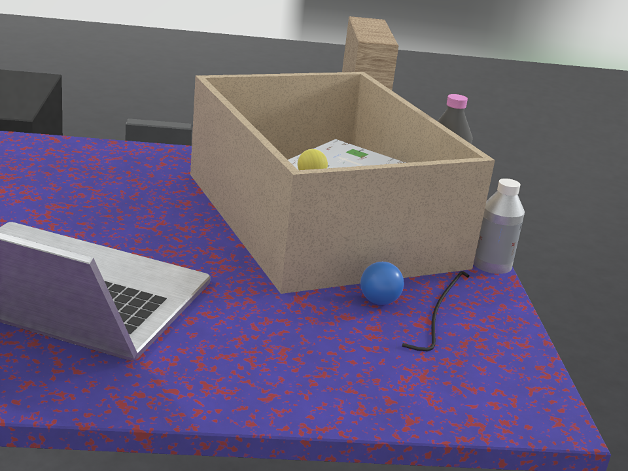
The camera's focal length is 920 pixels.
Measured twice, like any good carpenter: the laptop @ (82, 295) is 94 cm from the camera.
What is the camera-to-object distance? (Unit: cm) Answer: 94 cm
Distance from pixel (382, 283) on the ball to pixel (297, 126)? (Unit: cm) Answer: approx. 47 cm
